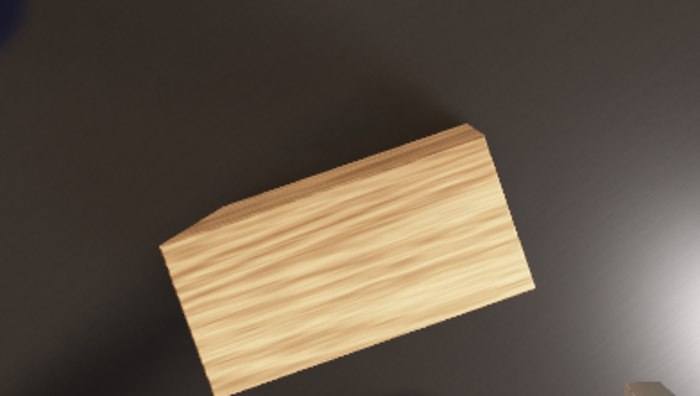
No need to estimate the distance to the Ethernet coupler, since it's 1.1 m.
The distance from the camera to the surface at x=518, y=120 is 0.27 m.
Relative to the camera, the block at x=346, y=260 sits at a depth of 0.21 m.
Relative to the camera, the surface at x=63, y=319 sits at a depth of 0.3 m.
